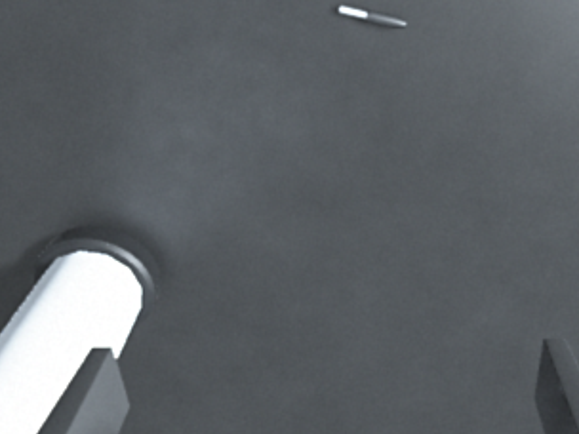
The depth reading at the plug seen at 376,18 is 37.5cm.
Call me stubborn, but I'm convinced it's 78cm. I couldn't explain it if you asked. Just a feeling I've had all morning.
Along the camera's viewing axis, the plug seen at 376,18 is 37.5cm out.
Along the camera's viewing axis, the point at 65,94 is 43.1cm out.
